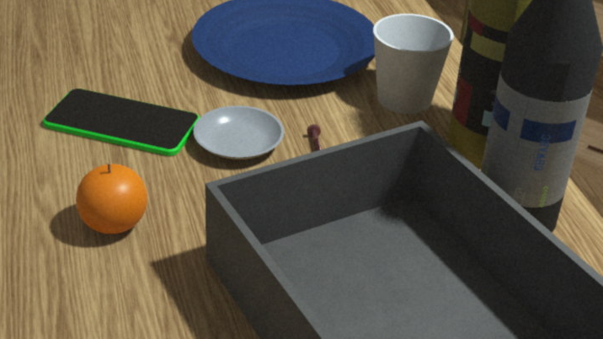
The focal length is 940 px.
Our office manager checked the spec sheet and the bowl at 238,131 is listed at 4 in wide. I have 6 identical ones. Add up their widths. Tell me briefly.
It works out to 24 in.
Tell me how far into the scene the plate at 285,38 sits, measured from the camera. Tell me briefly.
The depth of the plate at 285,38 is 50 in.
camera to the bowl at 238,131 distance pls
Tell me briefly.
Measured from the camera, the bowl at 238,131 is 43 in away.
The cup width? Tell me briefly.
The true width of the cup is 3 in.
